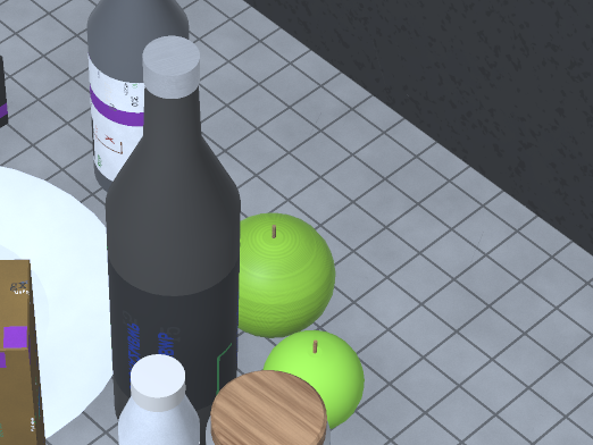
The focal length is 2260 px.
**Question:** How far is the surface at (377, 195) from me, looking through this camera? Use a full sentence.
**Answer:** Relative to the camera, the surface at (377, 195) sits at a depth of 1.53 m.

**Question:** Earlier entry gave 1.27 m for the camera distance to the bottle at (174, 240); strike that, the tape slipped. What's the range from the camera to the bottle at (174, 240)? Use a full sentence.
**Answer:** Along the camera's viewing axis, the bottle at (174, 240) is 1.24 m out.

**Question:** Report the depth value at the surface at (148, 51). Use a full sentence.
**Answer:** The camera is separated from the surface at (148, 51) by 1.18 m.

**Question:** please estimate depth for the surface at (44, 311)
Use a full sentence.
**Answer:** The surface at (44, 311) is at a depth of 1.44 m.

